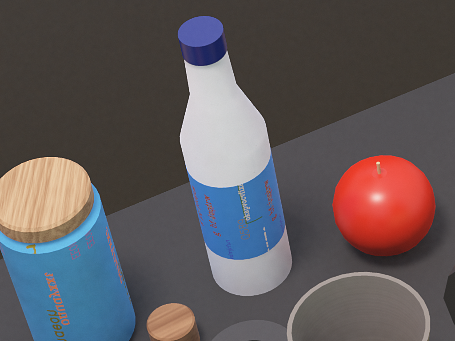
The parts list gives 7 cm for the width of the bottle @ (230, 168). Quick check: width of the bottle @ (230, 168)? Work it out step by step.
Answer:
Real size: about 7.0 cm, as given
Answer: 7.0 cm
